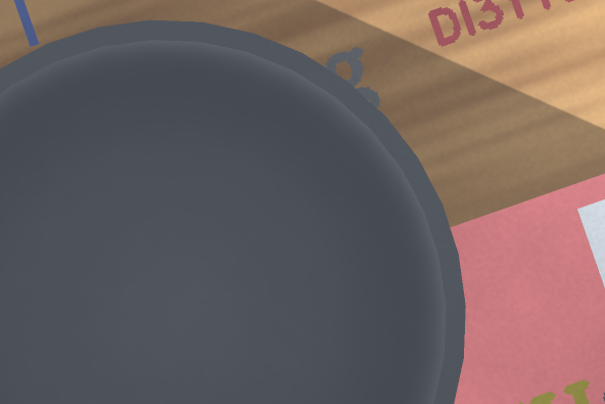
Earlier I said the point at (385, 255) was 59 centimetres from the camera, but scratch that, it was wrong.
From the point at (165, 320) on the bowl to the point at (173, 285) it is 0.6 centimetres.
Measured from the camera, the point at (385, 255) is 61.4 centimetres away.
